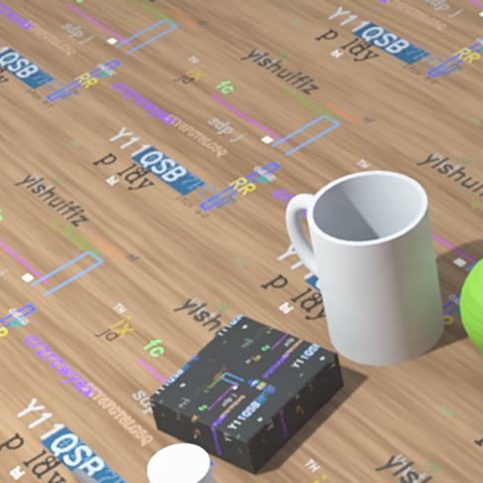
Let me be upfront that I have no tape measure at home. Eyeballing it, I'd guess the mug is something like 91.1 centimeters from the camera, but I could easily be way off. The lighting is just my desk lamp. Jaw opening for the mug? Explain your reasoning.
Distance ≈ 117.2 cm
Endpoints: (317, 277), (435, 260)
Span in pixels = √((435 - 317)² + (277 - 260)²) = 119 px
Focal length ≈ 1970 px
Actual span = distance × span in pixels / focal length = 117.2 × 119 / 1970 = 7.1 cm
